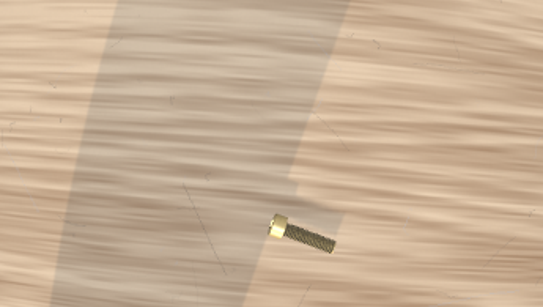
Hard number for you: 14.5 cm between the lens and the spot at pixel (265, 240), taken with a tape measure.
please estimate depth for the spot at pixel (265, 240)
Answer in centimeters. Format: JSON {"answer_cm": 14.5}
